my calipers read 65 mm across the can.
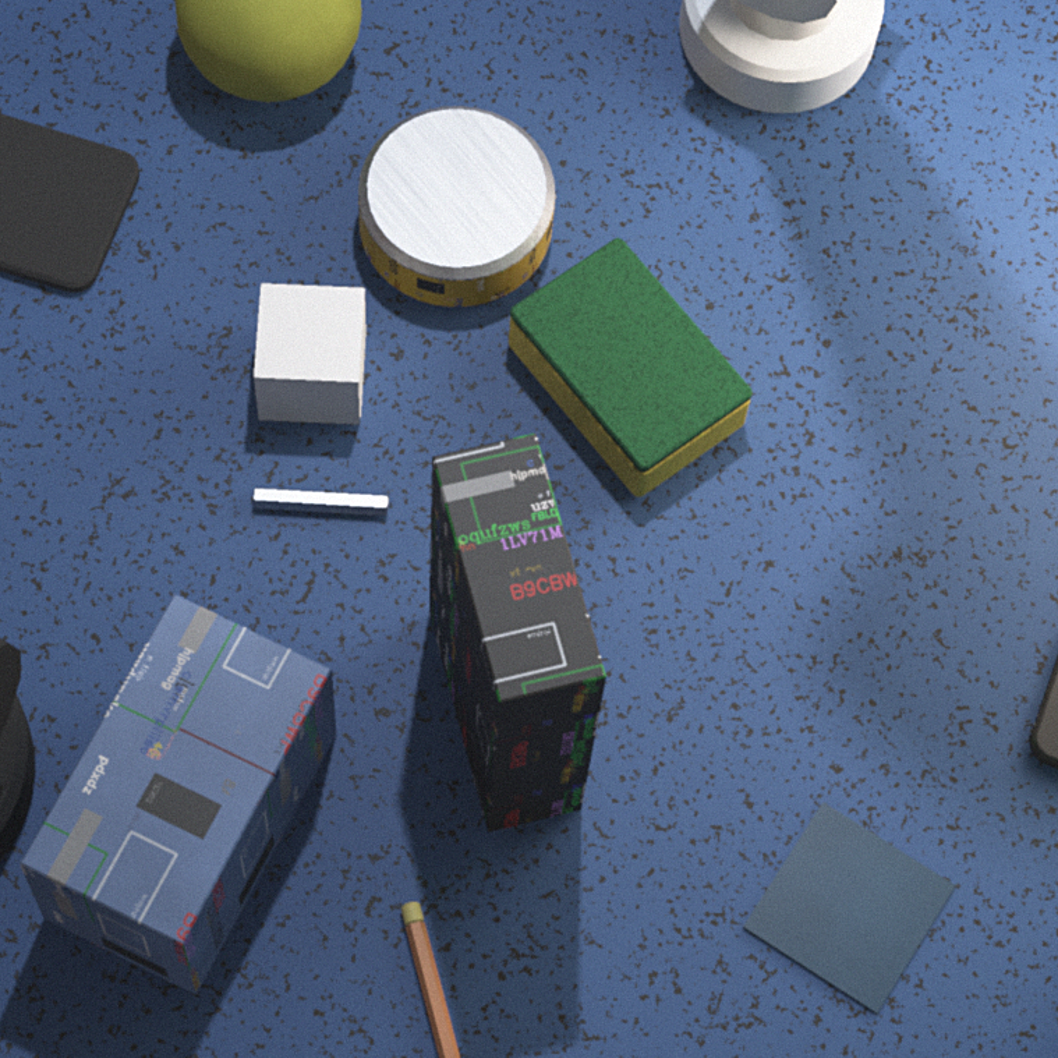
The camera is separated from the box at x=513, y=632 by 813 mm.
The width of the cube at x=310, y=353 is 34 mm.
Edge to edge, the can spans 65 mm.
